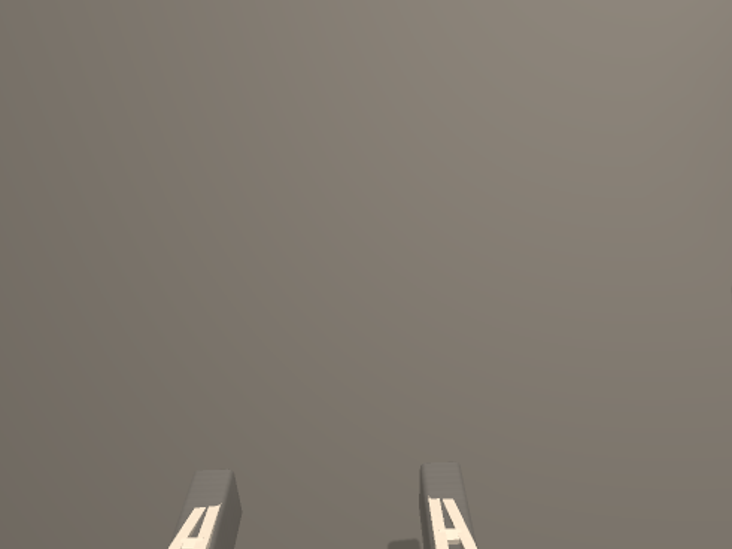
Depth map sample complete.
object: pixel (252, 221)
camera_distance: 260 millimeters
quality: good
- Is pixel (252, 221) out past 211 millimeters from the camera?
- yes
